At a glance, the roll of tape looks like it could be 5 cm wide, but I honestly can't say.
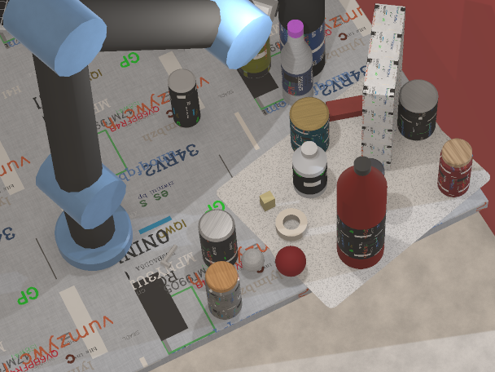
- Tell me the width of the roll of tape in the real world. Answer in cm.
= 6
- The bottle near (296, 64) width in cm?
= 6
